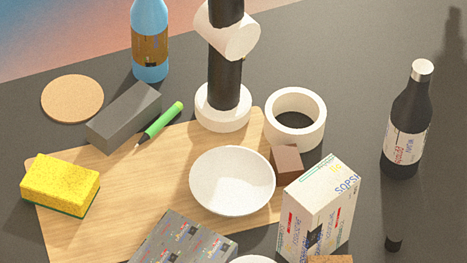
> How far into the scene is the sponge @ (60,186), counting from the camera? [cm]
168 cm
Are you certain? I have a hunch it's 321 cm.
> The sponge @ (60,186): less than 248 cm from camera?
yes
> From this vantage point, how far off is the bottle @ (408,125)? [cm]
165 cm
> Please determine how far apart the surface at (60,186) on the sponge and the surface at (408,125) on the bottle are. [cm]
52 cm
